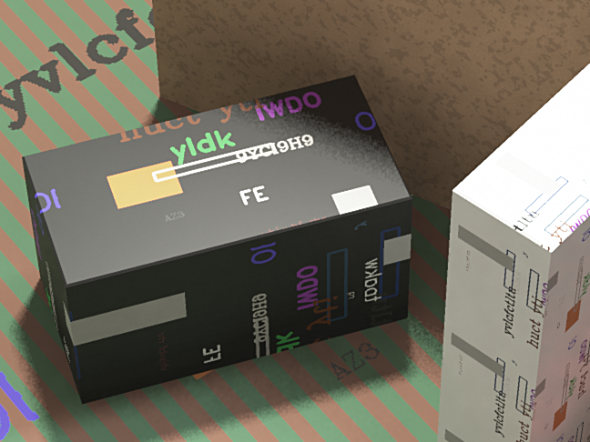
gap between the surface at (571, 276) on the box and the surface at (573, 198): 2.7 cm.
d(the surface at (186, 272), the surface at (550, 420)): 13.9 cm
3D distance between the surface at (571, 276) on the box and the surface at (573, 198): 2.7 cm
